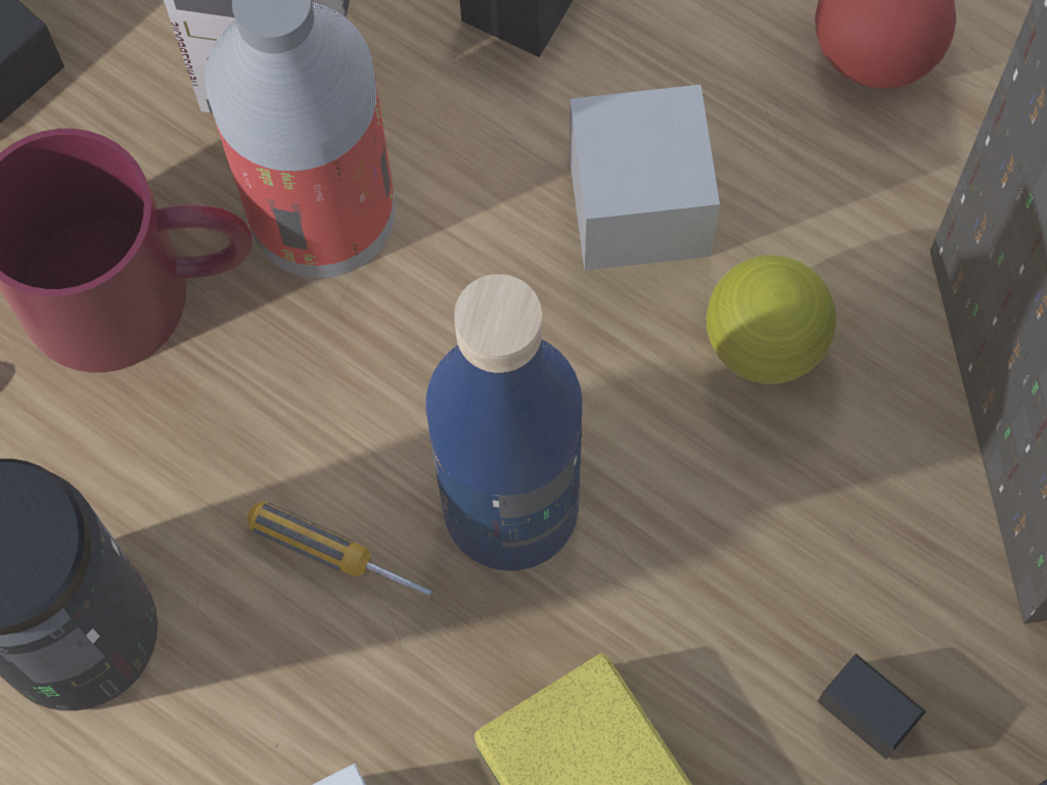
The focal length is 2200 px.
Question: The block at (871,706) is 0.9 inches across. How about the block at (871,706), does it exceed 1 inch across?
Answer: no

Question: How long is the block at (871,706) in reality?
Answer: 1.3 inches

